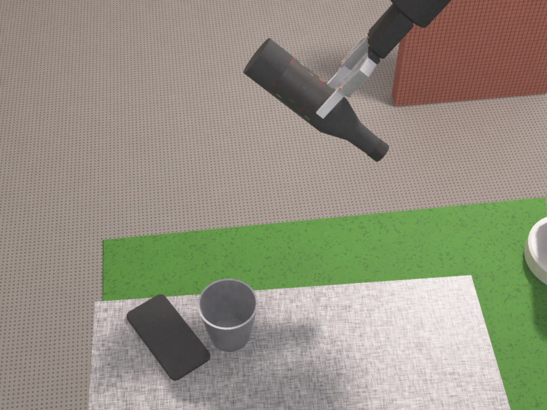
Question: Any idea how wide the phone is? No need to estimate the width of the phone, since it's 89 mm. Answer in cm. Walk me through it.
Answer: Physical span ≈ 8.9 cm (as stated)
So the width is 8.9 cm.
